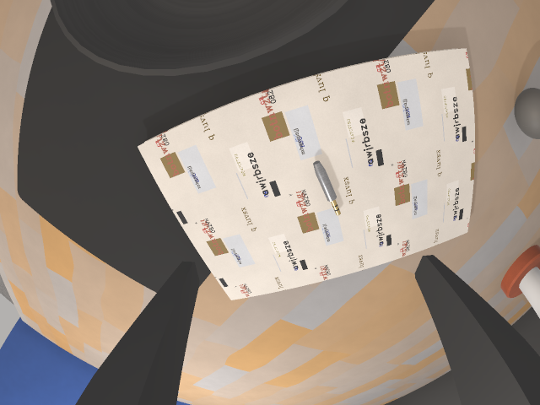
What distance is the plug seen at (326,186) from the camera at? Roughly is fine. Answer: 15 centimetres
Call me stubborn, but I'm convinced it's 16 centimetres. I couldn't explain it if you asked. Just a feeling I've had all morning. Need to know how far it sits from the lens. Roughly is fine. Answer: 15 centimetres
